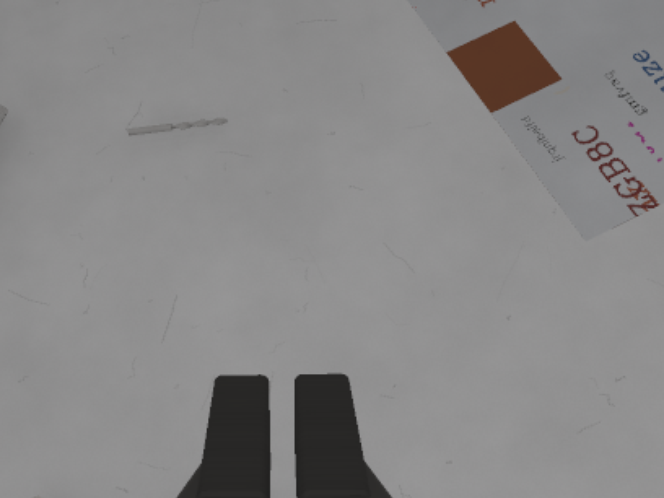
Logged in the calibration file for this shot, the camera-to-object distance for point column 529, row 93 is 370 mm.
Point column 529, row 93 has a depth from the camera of 370 mm.
